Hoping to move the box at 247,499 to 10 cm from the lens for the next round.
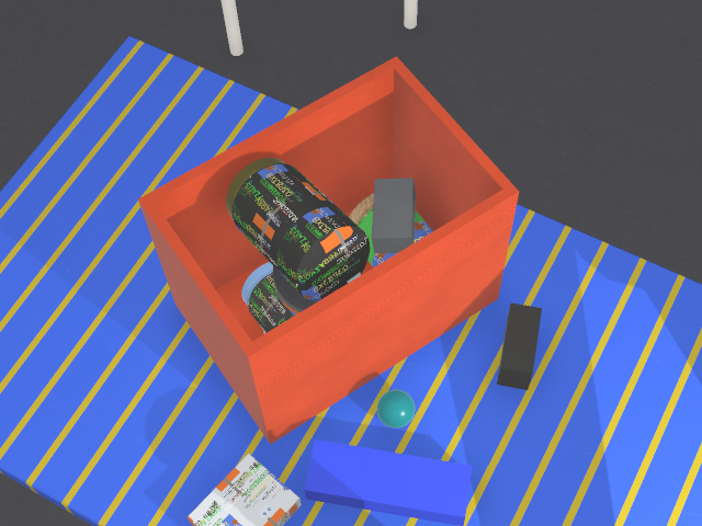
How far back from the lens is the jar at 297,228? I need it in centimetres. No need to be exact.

approximately 102 cm

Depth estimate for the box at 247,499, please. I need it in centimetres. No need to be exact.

approximately 111 cm

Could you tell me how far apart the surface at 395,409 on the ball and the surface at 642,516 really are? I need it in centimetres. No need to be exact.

approximately 27 cm

